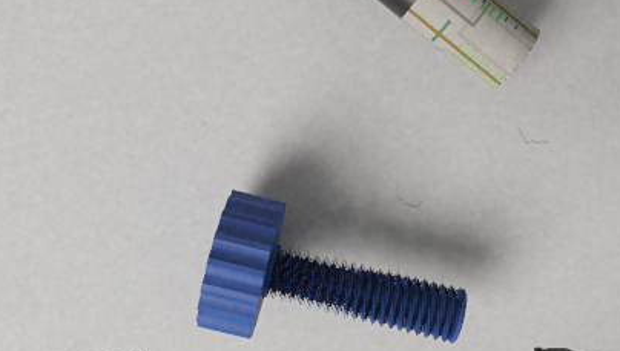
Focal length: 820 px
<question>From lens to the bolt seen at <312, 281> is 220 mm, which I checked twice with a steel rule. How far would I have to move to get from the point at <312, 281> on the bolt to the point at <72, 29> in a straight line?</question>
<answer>About 99 mm</answer>
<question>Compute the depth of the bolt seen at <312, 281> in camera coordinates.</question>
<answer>220 mm</answer>
